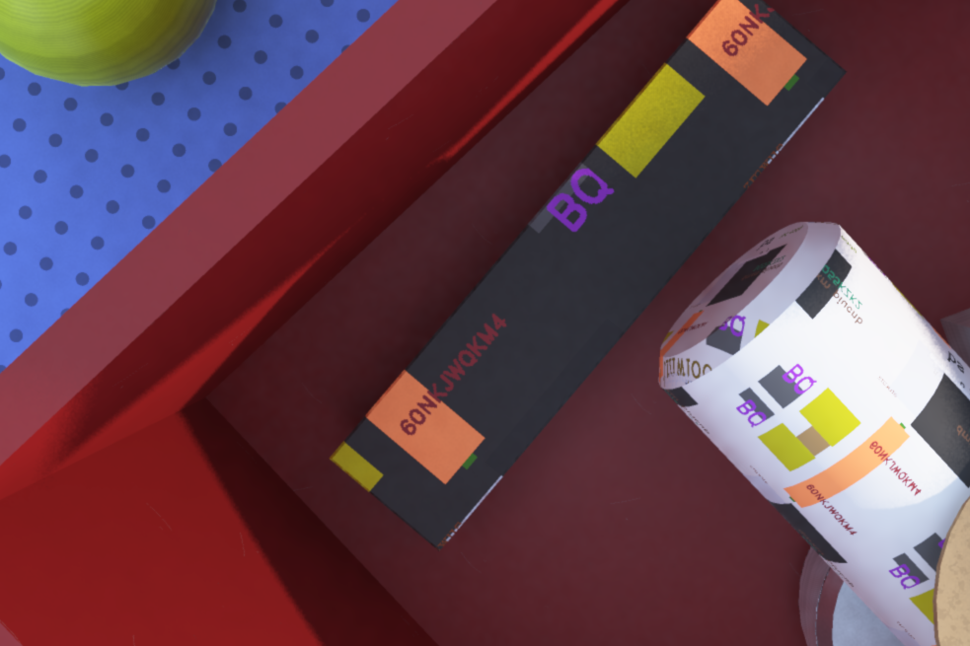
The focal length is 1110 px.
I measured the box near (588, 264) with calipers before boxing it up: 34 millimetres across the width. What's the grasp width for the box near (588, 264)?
34 millimetres

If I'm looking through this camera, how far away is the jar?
210 millimetres

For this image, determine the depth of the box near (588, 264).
261 millimetres

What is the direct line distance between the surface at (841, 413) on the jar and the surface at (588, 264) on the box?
74 millimetres

